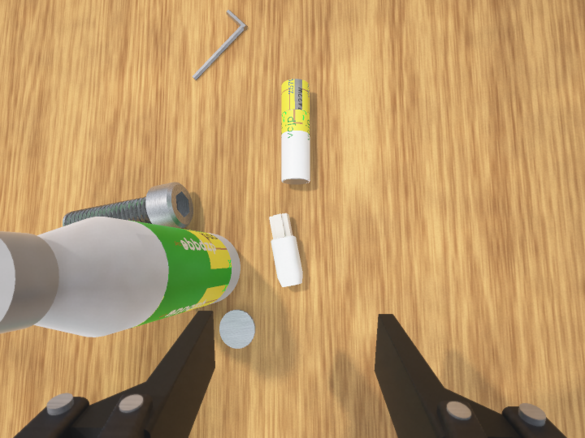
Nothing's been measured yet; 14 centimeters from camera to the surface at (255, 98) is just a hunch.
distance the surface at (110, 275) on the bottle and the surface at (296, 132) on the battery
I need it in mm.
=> Approximately 133 millimetres.
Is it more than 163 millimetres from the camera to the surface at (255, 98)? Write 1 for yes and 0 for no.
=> 1
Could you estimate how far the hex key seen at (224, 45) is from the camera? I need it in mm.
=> Around 240 millimetres.
